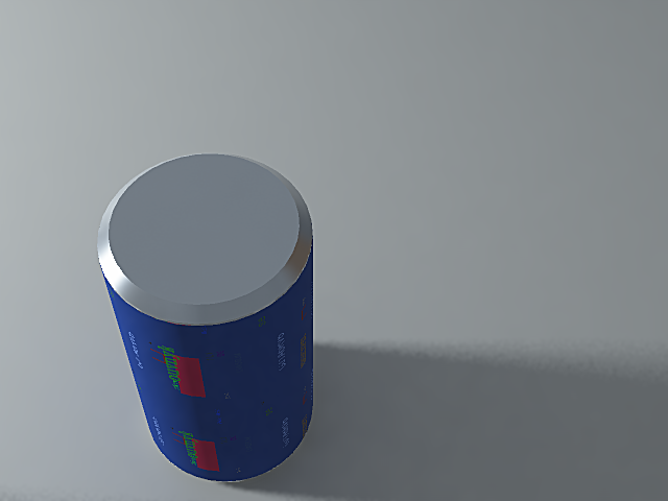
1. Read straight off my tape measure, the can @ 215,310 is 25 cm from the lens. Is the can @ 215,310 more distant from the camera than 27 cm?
Nope.
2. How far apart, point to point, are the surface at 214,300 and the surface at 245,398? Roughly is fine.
Roughly 5 cm.
